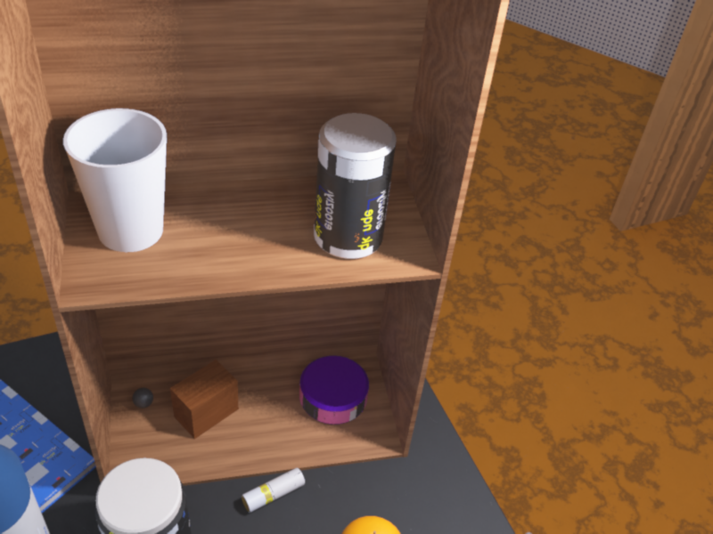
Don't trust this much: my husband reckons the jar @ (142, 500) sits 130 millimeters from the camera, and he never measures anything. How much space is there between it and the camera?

790 millimeters

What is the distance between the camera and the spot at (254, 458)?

942 millimeters

